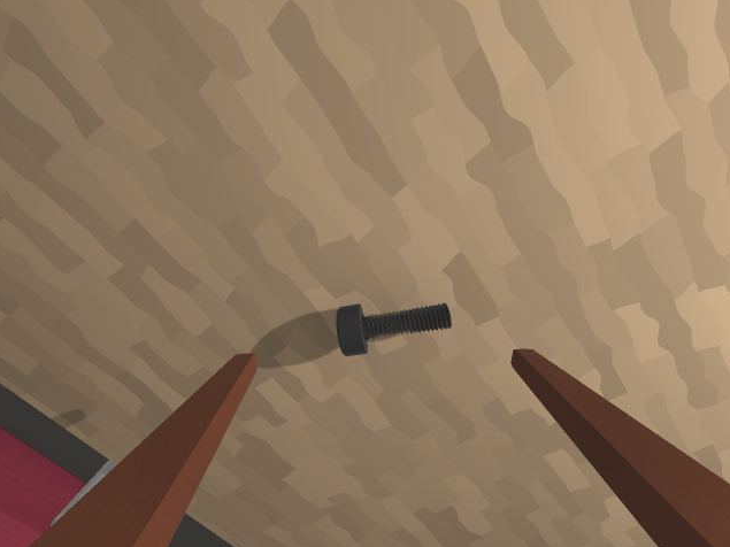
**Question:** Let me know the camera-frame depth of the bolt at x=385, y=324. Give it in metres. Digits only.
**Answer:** 0.203

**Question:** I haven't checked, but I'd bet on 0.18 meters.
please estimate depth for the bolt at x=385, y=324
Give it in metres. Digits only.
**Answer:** 0.203

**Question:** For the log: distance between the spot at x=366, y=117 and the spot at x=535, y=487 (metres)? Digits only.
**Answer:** 0.391

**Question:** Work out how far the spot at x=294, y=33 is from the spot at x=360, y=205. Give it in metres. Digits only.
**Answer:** 0.109

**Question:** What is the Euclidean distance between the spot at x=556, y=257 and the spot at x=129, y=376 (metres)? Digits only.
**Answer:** 0.379

